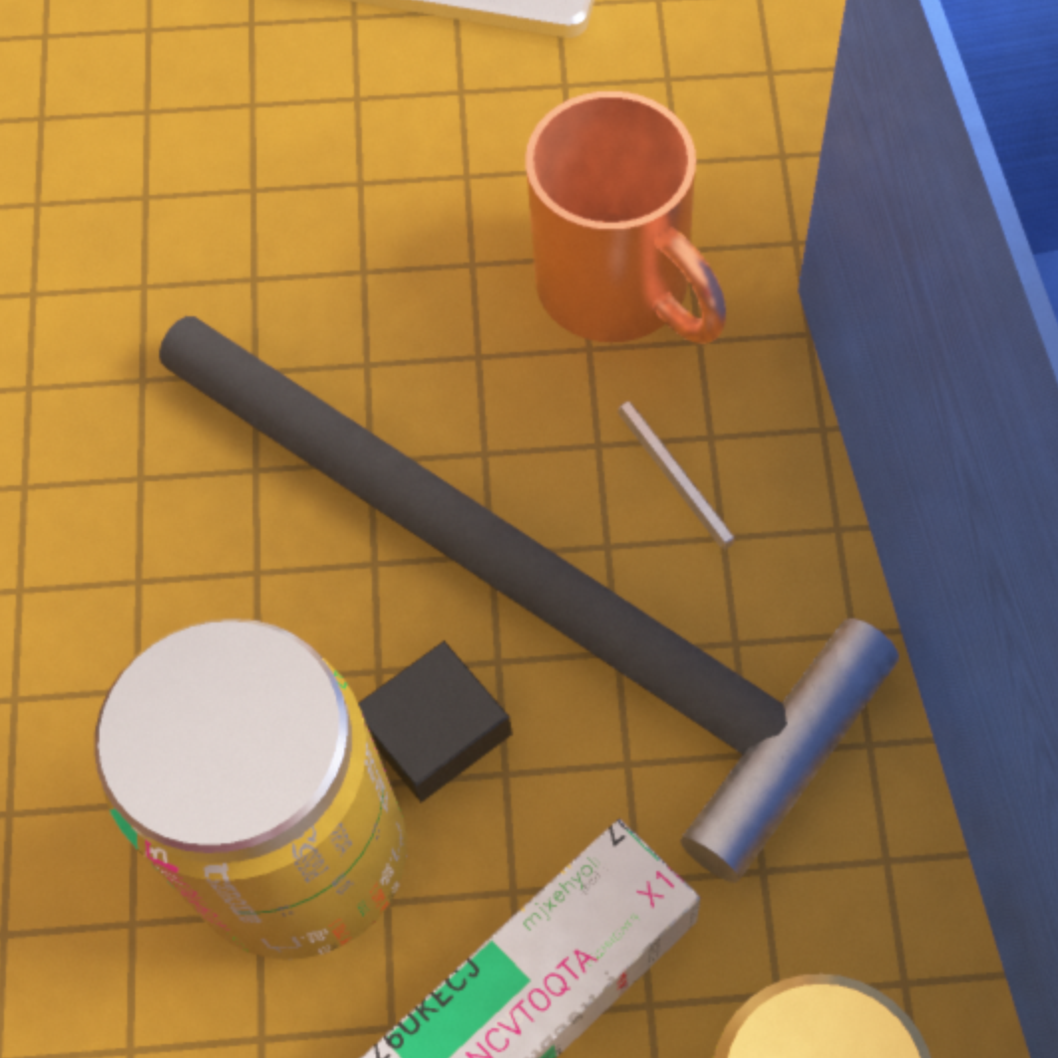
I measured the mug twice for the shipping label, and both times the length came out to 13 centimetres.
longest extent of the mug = 13 centimetres
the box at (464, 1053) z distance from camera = 75 centimetres
